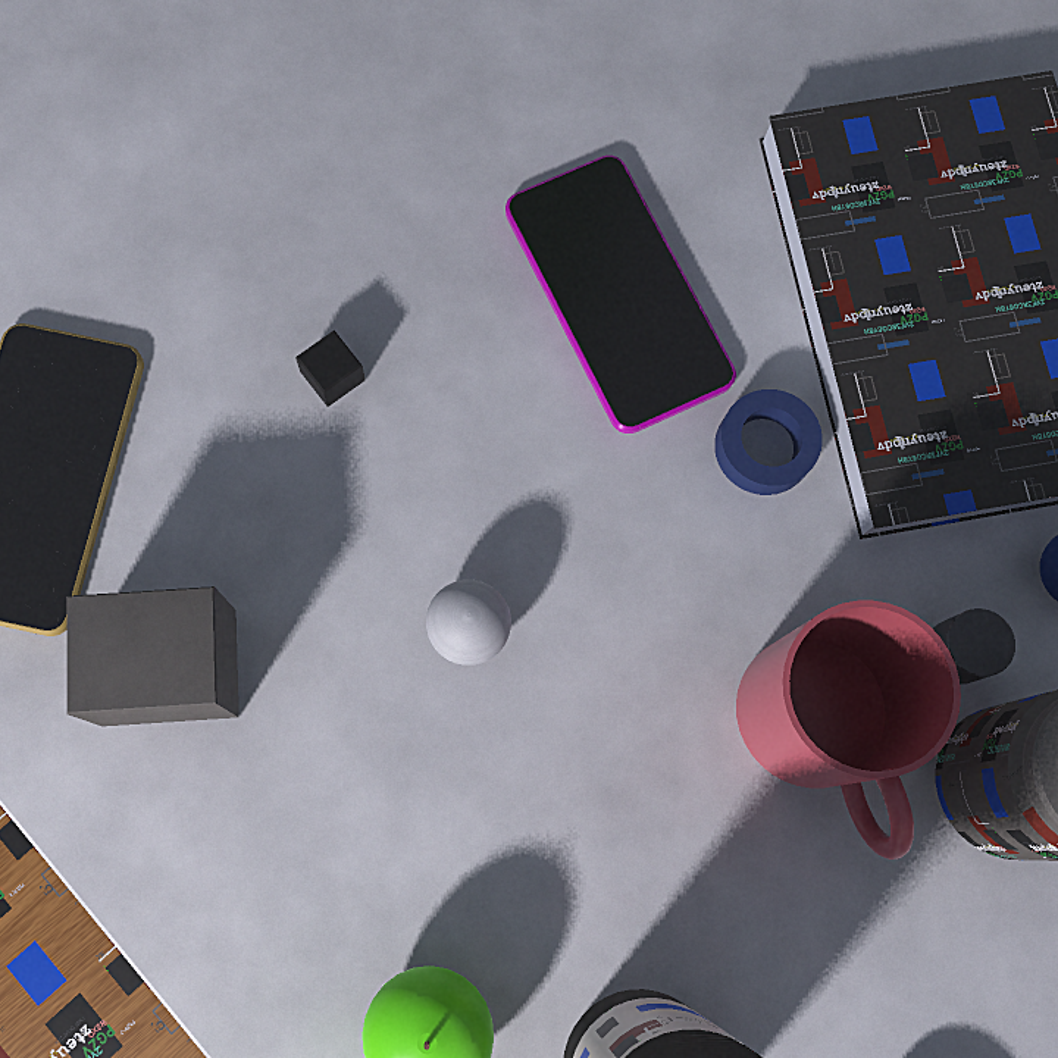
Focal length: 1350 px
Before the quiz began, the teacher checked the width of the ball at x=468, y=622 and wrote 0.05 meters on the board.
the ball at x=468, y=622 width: 0.05 meters.
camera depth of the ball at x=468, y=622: 0.8 meters.
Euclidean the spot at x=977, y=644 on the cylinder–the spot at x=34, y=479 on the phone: 0.59 meters.
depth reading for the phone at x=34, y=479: 0.86 meters.
